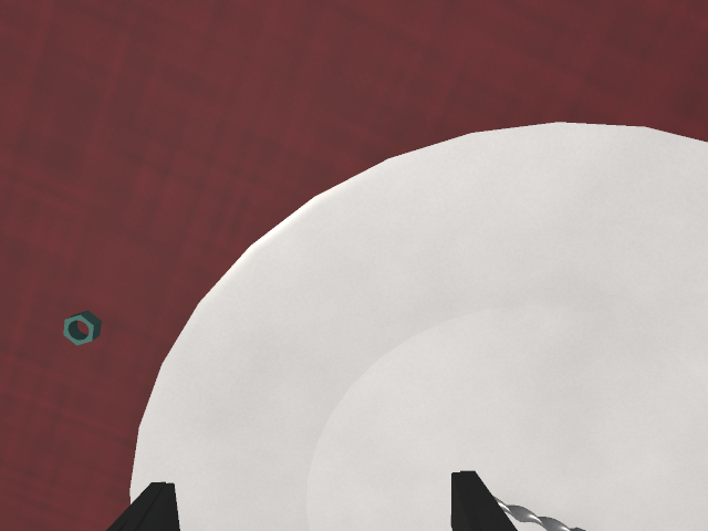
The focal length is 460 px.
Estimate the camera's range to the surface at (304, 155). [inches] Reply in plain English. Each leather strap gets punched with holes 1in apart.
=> 5.8in from the camera.
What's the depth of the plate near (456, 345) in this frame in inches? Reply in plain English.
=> Looks like 6.1in.
